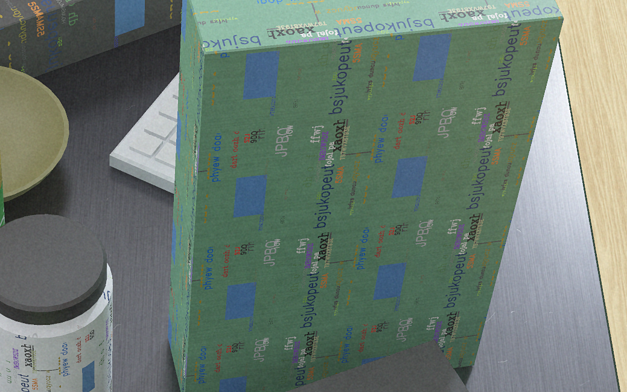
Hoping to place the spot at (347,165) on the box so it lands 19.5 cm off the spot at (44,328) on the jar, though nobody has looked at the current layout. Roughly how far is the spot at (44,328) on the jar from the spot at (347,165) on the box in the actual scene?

18.2 cm.

